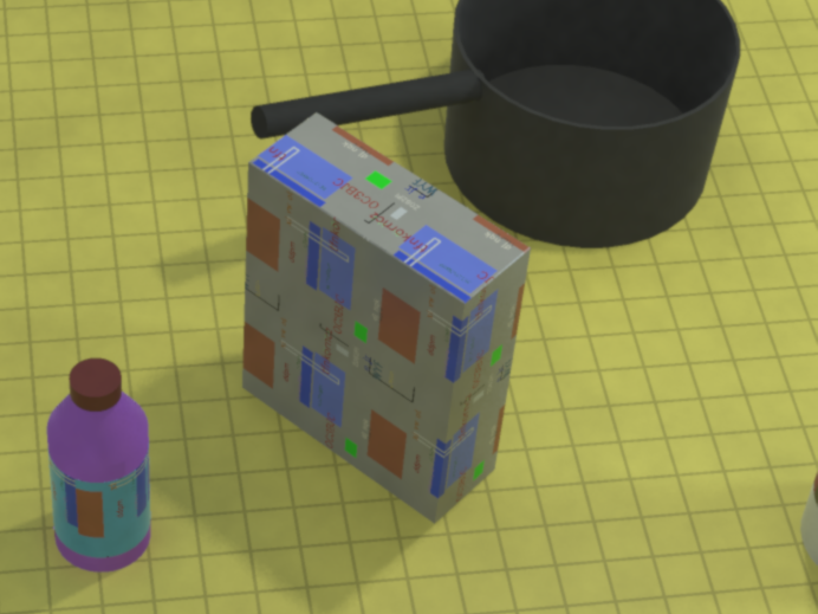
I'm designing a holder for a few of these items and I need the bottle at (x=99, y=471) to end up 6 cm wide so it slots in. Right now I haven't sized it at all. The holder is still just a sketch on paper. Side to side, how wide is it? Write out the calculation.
Depth ≈ 132.5 cm
Opposite edges: (50, 466), (148, 463)
Apparent span = sqrt((148 - 50)^2 + (466 - 463)^2) = 98 px
Focal length ≈ 2260 px
True span = depth * apparent span / focal length = 132.5 * 98 / 2260 = 5.7 cm
